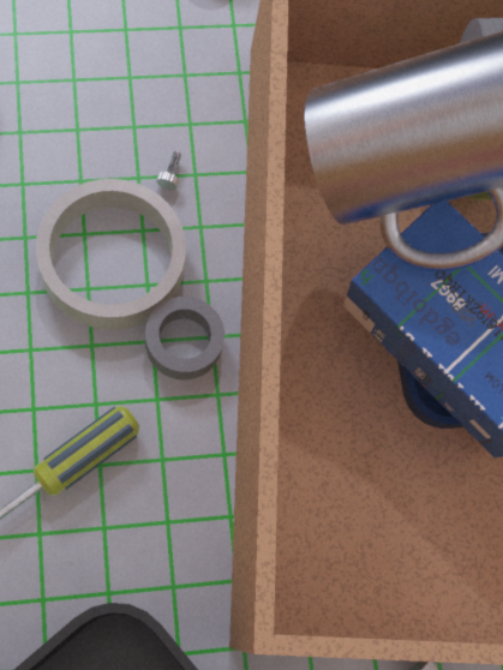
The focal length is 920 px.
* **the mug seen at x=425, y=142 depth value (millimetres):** 456
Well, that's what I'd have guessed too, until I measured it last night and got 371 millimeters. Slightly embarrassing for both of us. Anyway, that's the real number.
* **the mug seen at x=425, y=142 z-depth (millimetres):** 371
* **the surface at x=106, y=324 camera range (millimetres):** 460
